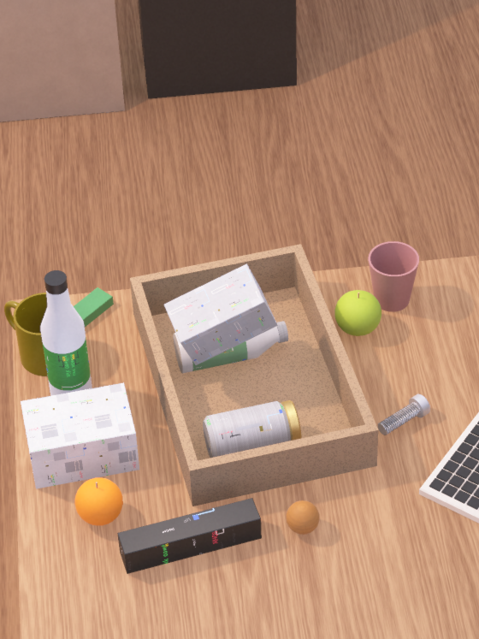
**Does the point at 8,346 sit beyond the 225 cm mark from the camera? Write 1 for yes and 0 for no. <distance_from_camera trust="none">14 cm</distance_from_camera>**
1

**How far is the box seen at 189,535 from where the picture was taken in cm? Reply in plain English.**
The depth at the box seen at 189,535 is 234 cm.

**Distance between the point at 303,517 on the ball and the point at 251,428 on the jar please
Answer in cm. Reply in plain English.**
A string stretched from the point at 303,517 on the ball to the point at 251,428 on the jar would measure 15 cm.

